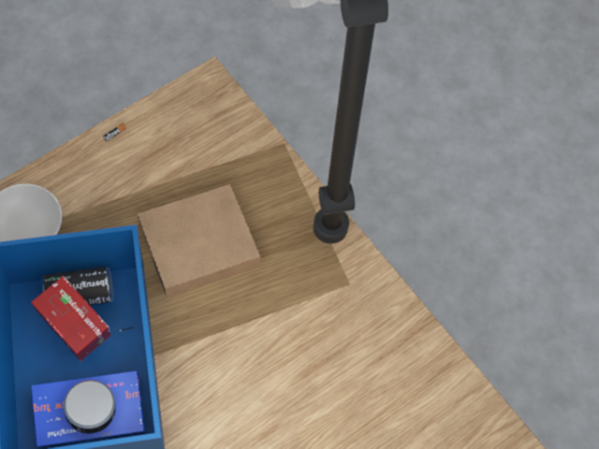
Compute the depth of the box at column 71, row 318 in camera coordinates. 1.74 m.
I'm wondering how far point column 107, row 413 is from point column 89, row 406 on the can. 0.03 m.
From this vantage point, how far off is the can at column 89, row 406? 1.7 m.
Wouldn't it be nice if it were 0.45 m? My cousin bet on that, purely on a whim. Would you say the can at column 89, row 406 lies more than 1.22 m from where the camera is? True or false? True.
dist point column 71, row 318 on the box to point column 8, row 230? 0.31 m.
